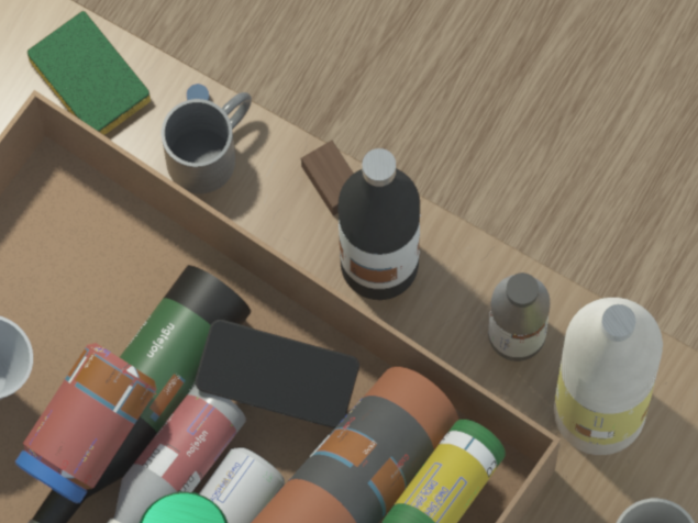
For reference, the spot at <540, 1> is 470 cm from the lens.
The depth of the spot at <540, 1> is 470 cm.
